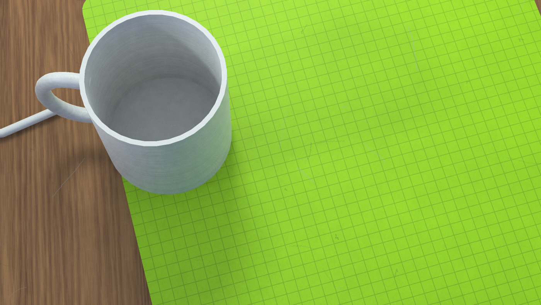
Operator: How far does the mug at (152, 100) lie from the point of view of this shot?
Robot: Maybe 652mm.
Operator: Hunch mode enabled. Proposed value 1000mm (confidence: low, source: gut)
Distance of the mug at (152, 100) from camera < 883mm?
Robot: yep
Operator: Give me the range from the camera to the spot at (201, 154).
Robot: Maybe 581mm.
